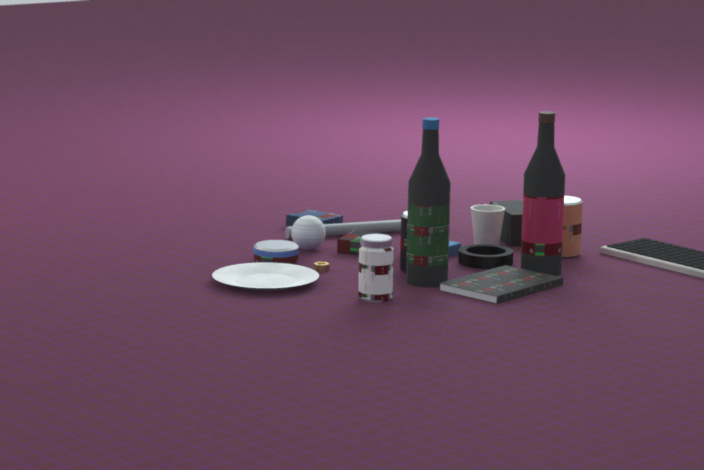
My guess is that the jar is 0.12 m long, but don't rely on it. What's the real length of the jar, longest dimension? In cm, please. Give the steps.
Distance ≈ 331.0 cm
Opposite edges: (375, 302), (376, 234)
Apparent span = sqrt((376 - 375)^2 + (302 - 234)^2) = 68 px
Focal length ≈ 1900 px
Physical span = distance * apparent span / focal length = 331.0 * 68 / 1900 = 11.8 cm
